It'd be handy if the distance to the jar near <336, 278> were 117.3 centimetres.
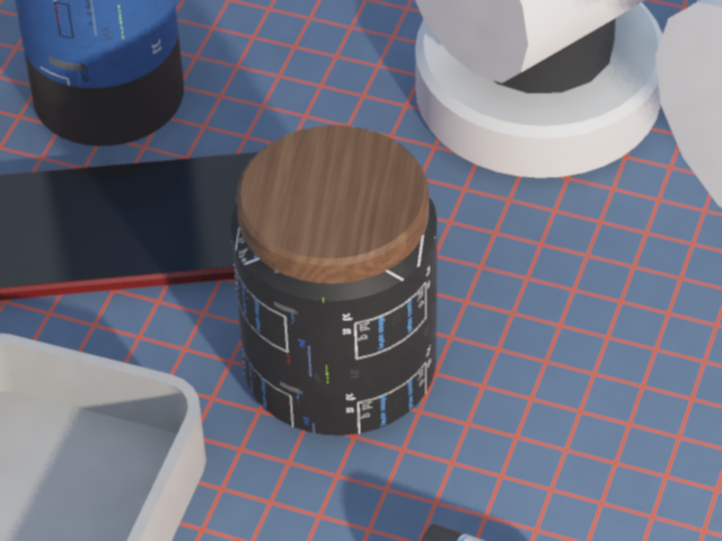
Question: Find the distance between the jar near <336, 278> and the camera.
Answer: 97.7 centimetres

